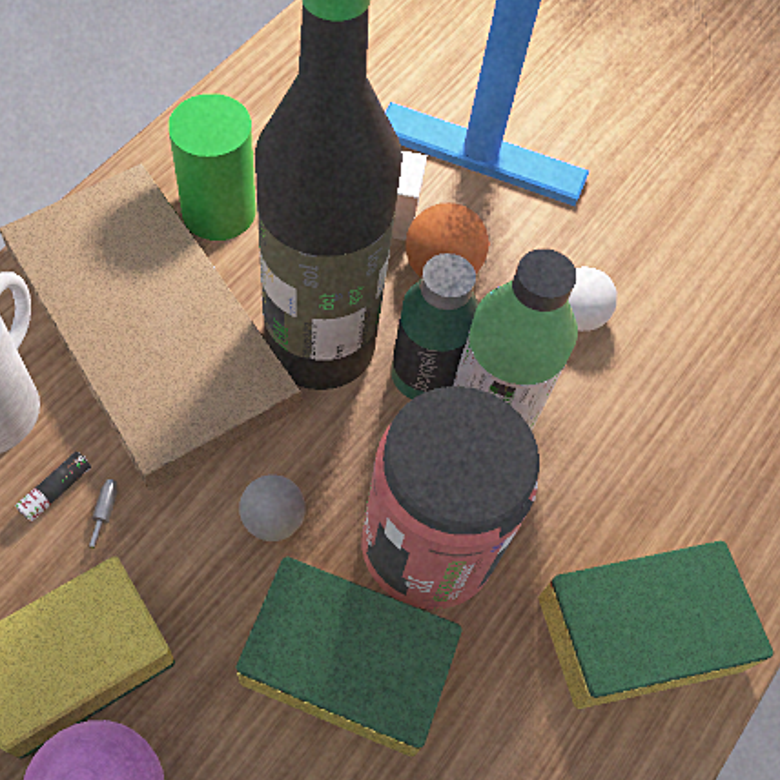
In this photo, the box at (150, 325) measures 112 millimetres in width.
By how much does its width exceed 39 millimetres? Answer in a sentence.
That comes to 73 millimetres.
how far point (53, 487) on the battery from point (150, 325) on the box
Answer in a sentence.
The Euclidean distance from point (53, 487) on the battery to point (150, 325) on the box measures 123 millimetres.
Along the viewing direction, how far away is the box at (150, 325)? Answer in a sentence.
The camera sees the box at (150, 325) at a depth of 639 millimetres.
